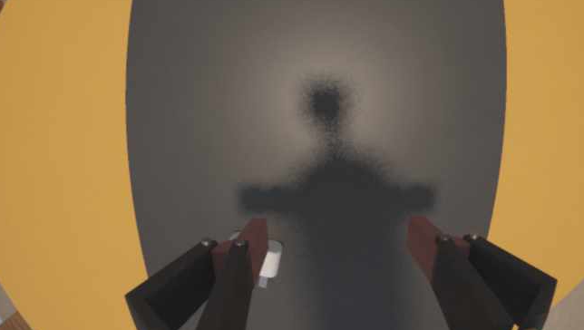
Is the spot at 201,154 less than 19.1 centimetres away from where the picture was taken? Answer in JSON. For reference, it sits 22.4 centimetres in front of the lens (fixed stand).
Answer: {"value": false}
